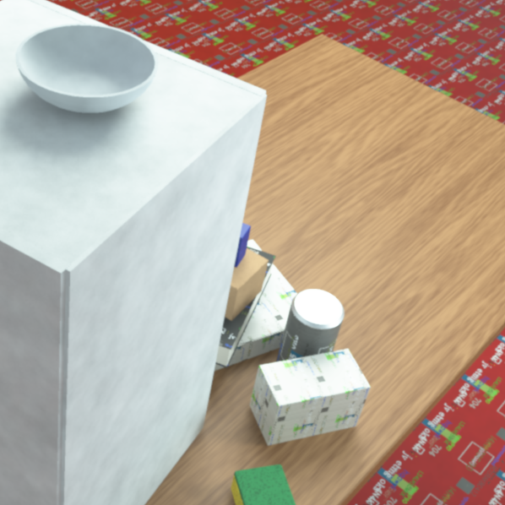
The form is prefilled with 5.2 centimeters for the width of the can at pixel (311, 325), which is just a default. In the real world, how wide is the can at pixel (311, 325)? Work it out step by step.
Depth ≈ 107.7 cm
Endpoints: (286, 323), (337, 336)
Size in pixels = sqrt((337 - 286)^2 + (336 - 323)^2) = 53 px
Focal length ≈ 880 px
True size = depth * size in pixels / focal length = 107.7 * 53 / 880 = 6.5 cm
